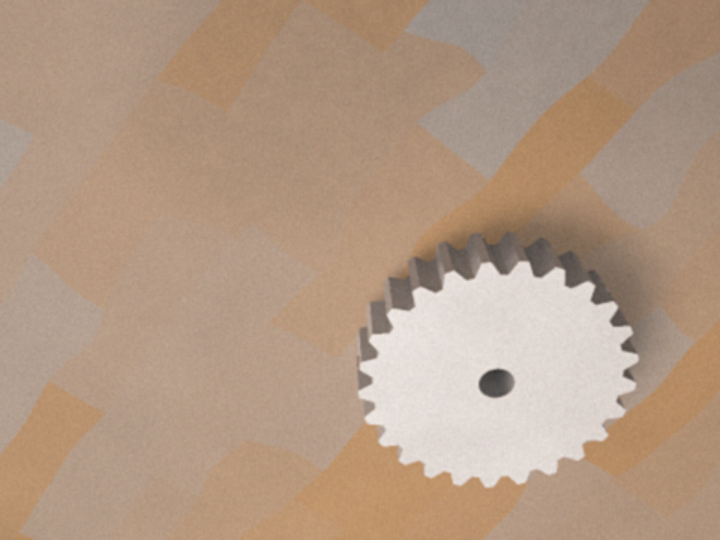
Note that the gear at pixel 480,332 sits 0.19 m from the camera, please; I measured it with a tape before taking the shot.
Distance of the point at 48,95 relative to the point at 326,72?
I get 0.062 m.
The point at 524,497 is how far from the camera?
0.236 m from the camera.
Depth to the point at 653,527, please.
0.243 m.
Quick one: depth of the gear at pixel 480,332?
That's given as 0.19 m.
